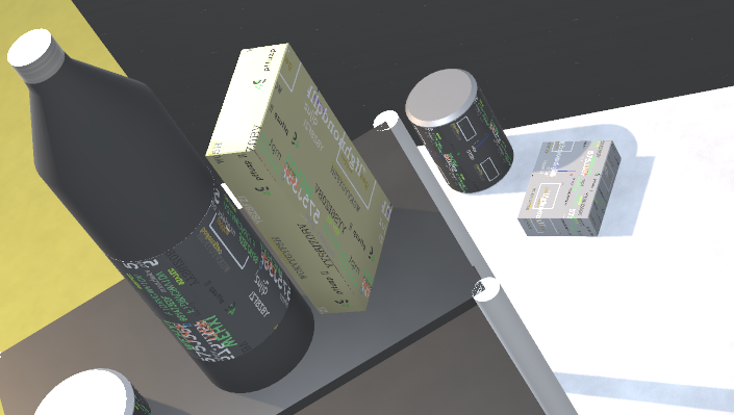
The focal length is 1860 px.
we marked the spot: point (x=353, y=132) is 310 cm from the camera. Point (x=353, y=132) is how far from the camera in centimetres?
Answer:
310
